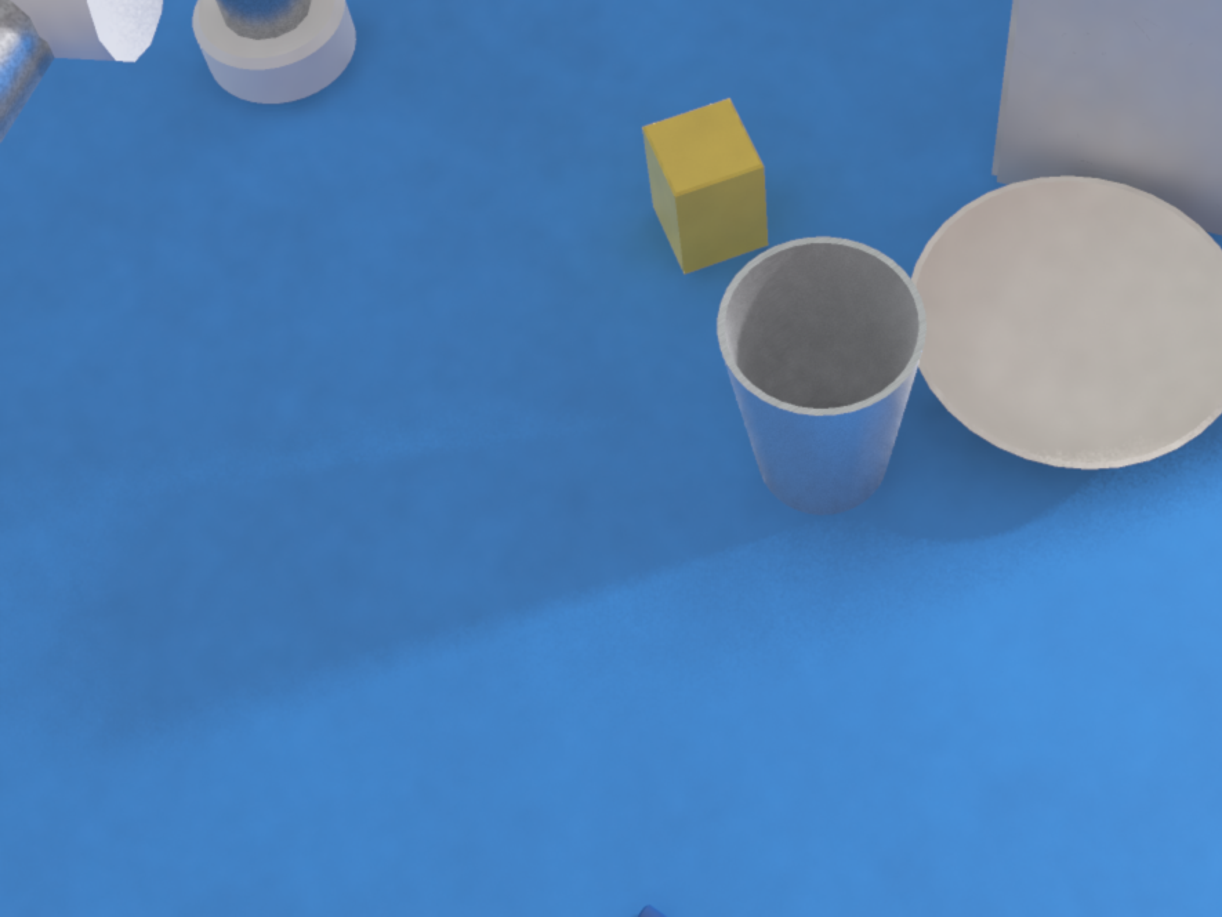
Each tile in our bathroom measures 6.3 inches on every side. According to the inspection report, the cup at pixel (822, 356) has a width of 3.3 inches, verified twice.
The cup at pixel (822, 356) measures 3.3 inches across.
